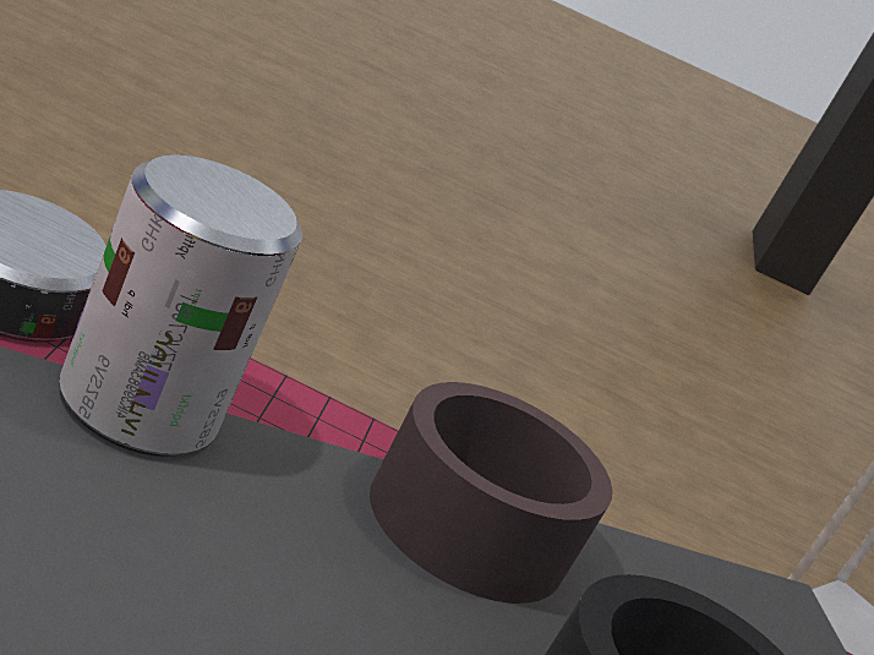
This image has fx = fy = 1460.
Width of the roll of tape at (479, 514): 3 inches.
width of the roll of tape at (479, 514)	3 inches.
